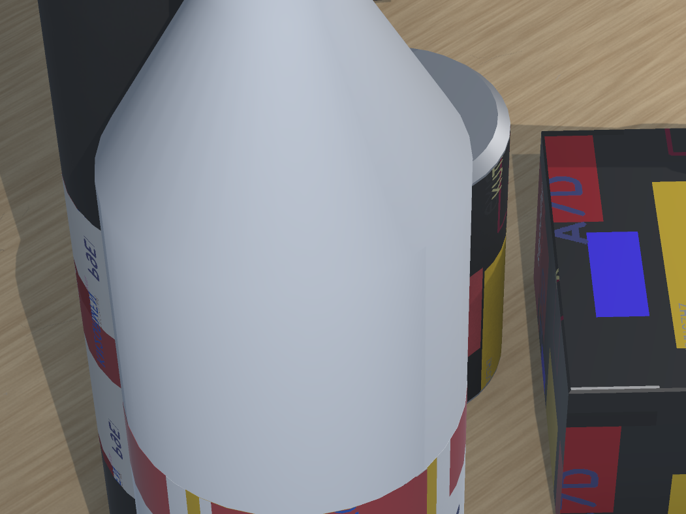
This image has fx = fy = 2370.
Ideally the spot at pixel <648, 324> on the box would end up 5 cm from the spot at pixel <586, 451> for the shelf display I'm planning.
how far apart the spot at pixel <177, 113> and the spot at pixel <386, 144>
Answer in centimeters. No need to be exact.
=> 5 cm
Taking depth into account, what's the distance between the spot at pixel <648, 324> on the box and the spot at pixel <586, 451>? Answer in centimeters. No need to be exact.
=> 4 cm
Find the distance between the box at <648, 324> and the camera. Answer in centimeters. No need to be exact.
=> 73 cm
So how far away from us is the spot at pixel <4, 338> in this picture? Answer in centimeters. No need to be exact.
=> 83 cm
